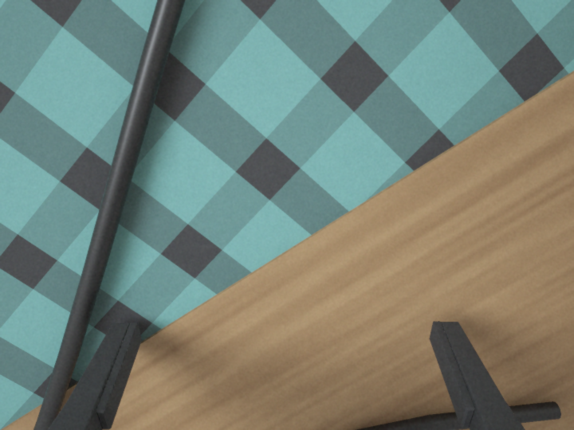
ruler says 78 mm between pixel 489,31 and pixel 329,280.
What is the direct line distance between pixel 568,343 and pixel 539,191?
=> 57 mm.
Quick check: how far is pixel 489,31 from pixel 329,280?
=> 78 mm.
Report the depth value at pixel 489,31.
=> 116 mm.
